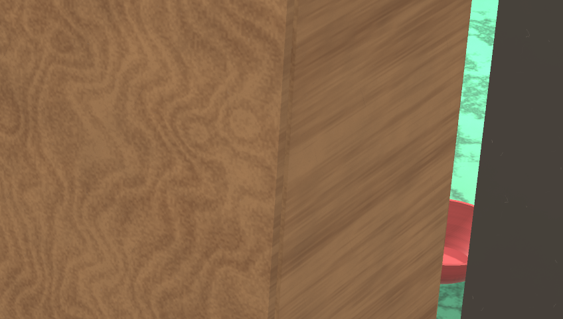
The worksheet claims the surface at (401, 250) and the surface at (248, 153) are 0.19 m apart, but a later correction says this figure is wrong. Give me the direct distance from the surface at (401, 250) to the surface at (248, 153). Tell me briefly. Close to 0.23 m.
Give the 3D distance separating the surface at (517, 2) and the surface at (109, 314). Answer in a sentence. It comes to 0.38 m.
